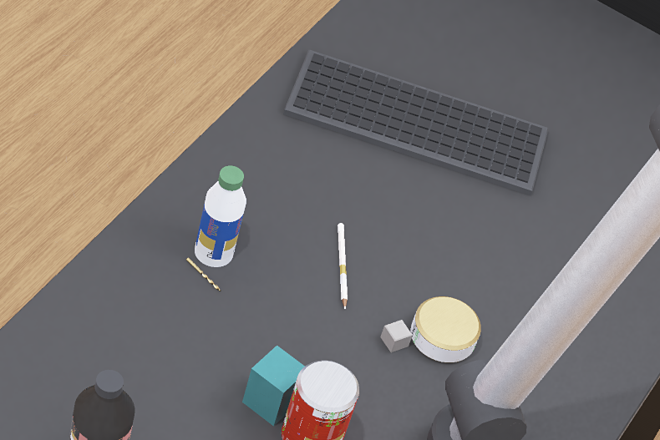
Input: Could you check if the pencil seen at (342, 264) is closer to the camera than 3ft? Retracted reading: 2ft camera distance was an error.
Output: No.
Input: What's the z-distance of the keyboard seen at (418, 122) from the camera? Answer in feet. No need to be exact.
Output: 9
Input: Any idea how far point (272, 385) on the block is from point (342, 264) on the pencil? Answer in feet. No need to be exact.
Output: 1
